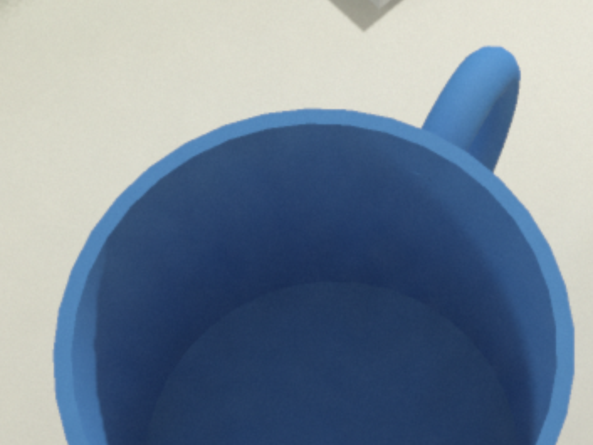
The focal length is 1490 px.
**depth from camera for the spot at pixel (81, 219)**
13.7 inches.

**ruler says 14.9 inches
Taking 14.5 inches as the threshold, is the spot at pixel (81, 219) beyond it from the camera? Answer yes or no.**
Yes.

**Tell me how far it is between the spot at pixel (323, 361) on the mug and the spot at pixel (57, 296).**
2.7 inches.

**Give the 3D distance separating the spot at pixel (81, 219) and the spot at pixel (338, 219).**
3.2 inches.

